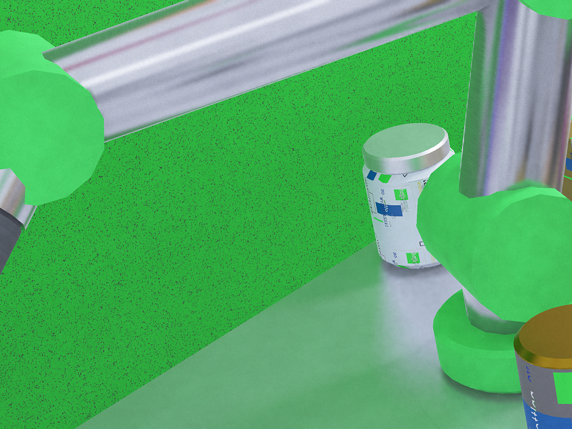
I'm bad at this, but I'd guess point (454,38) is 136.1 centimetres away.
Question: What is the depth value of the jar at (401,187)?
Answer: 140.3 centimetres

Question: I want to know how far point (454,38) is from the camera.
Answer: 175 centimetres

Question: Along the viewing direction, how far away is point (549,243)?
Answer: 120.4 centimetres

